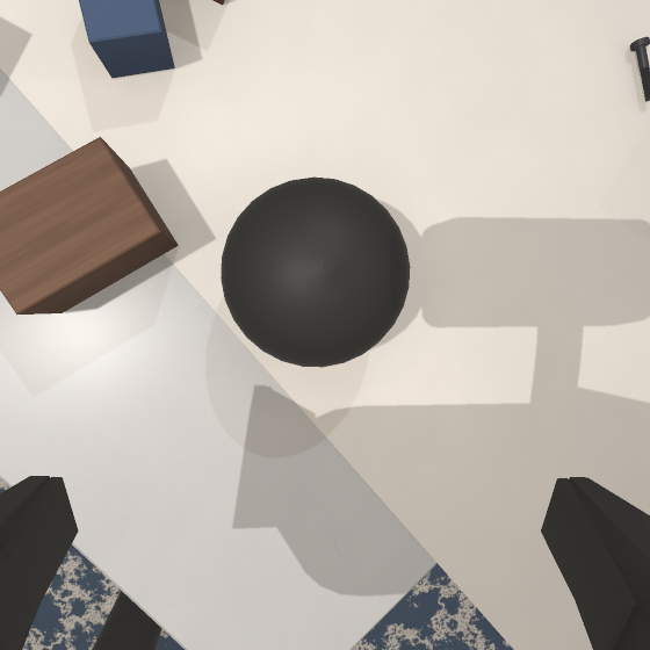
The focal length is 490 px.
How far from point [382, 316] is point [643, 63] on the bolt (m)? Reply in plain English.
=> Close to 0.182 metres.
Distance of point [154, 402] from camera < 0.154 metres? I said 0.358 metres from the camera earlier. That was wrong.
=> No
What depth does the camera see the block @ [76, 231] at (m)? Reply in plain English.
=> I'd say 0.159 metres.
